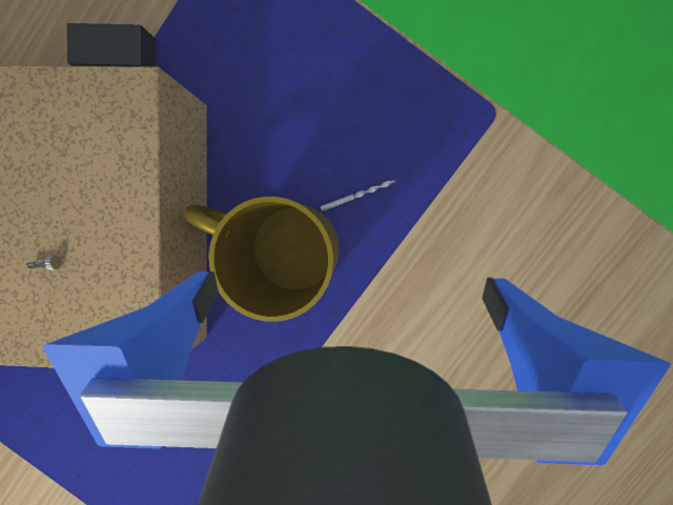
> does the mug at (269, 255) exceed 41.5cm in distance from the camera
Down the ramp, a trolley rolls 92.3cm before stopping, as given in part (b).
No.
